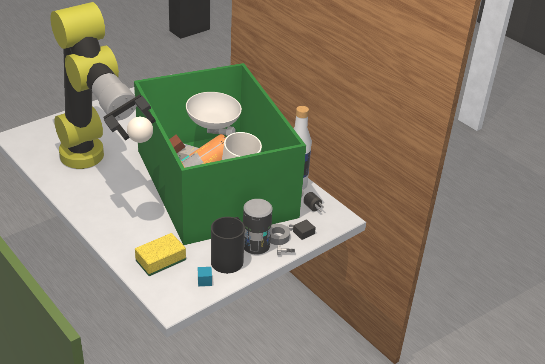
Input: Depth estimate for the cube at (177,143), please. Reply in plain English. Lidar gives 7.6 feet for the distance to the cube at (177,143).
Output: The depth of the cube at (177,143) is 7.6 feet.
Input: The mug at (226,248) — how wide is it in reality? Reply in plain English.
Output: The true width of the mug at (226,248) is 0.3 feet.
